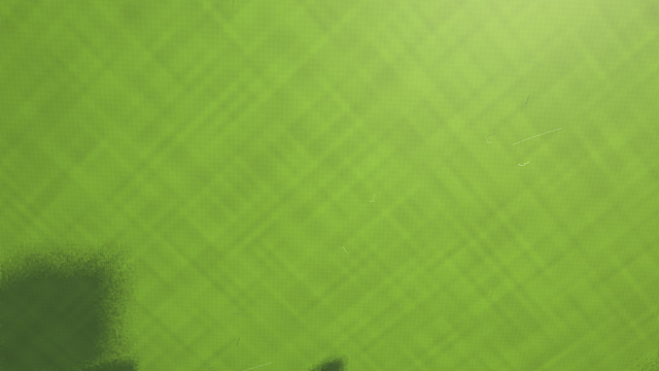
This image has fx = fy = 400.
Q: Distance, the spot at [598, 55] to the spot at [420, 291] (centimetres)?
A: 11.1
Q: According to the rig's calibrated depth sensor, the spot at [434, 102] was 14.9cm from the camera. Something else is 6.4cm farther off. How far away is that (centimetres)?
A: 21.3
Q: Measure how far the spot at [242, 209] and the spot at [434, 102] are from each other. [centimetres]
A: 8.5
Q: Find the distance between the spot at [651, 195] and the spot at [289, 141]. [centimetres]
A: 14.4
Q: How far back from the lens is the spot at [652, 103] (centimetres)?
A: 14.9
